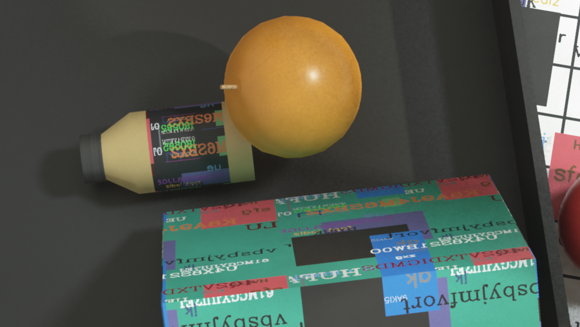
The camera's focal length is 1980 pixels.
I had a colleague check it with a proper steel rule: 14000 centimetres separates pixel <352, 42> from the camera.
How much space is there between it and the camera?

I think there's been a mix-up: it looks like 125.4 centimetres, not 14000 centimetres.

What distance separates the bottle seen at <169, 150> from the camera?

roughly 118.8 centimetres

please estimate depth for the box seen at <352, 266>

roughly 106.6 centimetres

